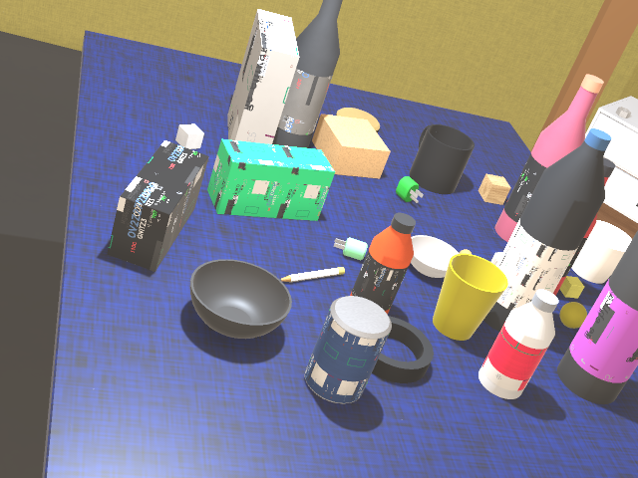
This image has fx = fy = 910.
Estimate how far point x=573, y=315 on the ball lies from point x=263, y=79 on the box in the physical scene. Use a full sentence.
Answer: Measured in 3D, the distance from point x=263, y=79 on the box to point x=573, y=315 on the ball is 58.7 cm.
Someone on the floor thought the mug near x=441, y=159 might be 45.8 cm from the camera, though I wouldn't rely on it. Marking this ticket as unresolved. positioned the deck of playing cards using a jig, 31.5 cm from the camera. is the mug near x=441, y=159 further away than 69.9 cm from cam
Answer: Yes.
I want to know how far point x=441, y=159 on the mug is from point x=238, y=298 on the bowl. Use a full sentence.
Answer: As the crow flies, point x=441, y=159 on the mug to point x=238, y=298 on the bowl is 55.7 cm.
